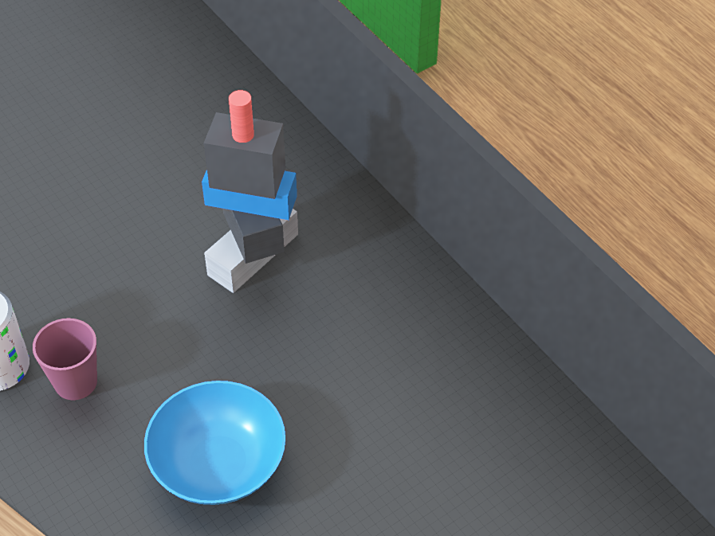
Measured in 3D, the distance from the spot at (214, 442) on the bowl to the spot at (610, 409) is 0.45 m.
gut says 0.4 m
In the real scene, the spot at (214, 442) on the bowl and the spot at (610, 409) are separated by 0.45 m, point to point.
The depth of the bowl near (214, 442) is 1.5 m.
